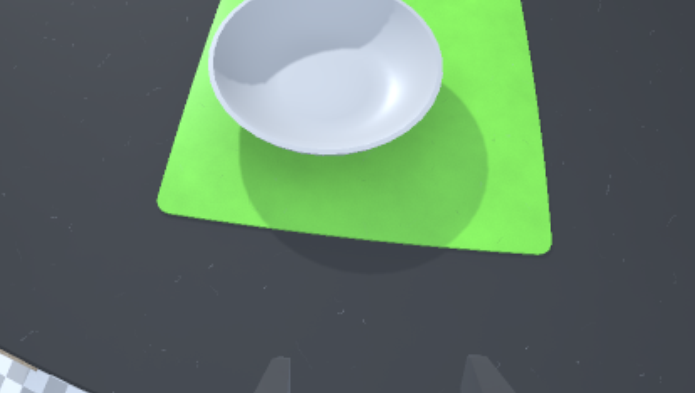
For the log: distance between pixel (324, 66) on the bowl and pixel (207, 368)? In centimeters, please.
That's roughly 19.8 cm.
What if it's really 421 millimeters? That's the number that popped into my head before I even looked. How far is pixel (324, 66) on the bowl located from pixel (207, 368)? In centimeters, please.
About 19.8 cm.
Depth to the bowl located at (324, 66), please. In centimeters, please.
Around 35.5 cm.
